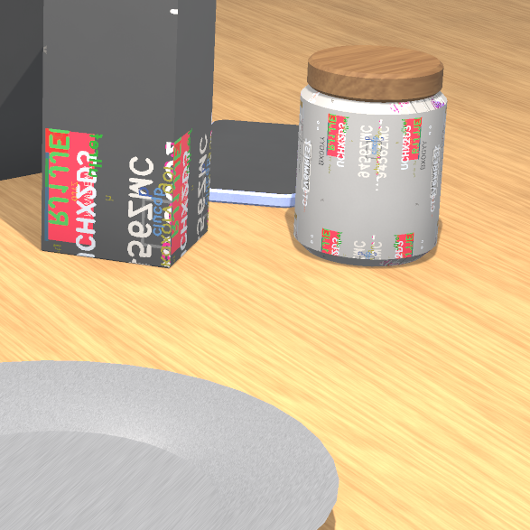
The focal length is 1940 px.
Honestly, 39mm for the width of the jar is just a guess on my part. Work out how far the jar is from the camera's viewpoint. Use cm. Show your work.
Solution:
Actual size ≈ 7.4 cm
Edges: (298, 152), (442, 159)
Size in pixels = √((442 − 298)² + (159 − 152)²) = 144 px
Distance from the camera = focal length × actual size ÷ size in pixels = 1940 × 7.4 ÷ 144 = 99.7 cm
